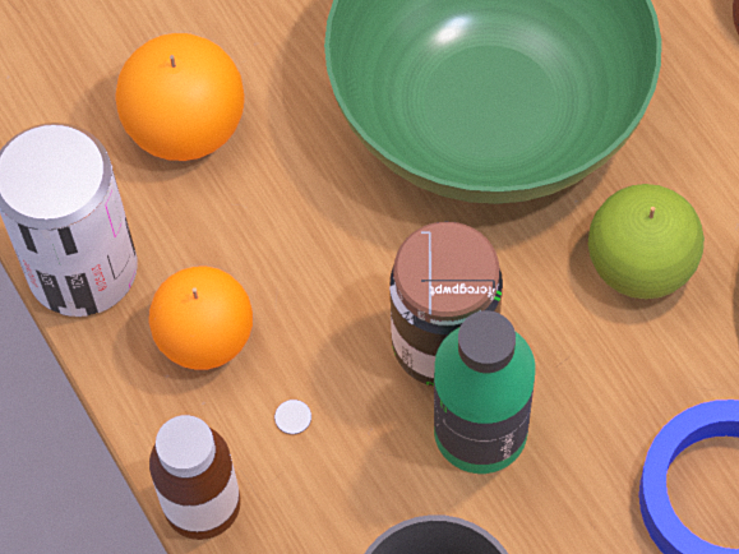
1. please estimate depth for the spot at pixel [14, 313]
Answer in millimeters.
Looks like 2259 millimetres.
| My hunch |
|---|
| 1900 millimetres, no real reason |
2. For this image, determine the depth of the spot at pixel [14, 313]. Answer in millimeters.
That's 2259 millimetres.
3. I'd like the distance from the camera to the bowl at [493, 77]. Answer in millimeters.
That's 1286 millimetres.
